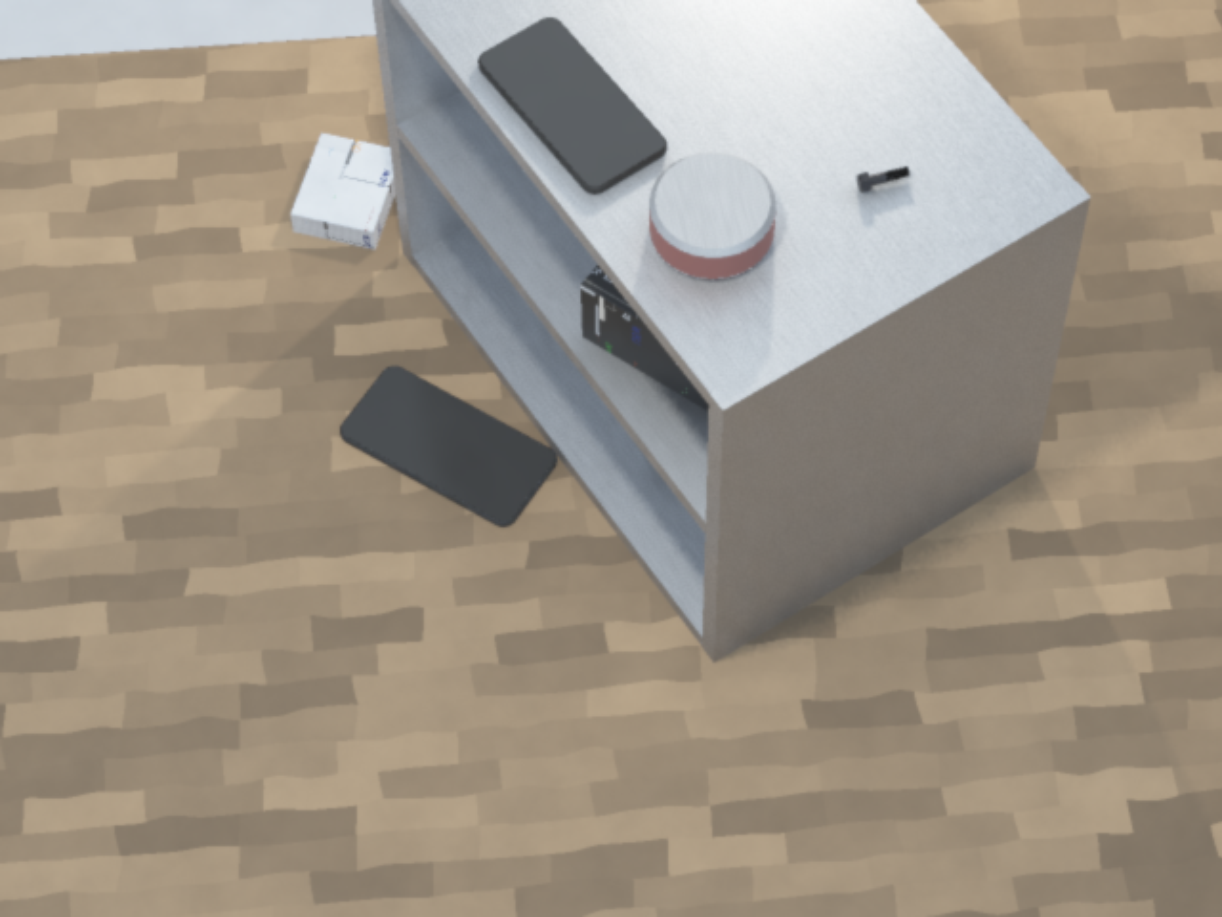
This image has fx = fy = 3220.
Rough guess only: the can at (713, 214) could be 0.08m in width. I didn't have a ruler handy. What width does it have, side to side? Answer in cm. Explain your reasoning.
Distance: about 214.3 cm
Edges: (650, 215), (774, 215)
Span in pixels = 774 - 650 = 124 px
Real span = distance * span in pixels / focal length = 214.3 * 124 / 3220 = 8.3 cm
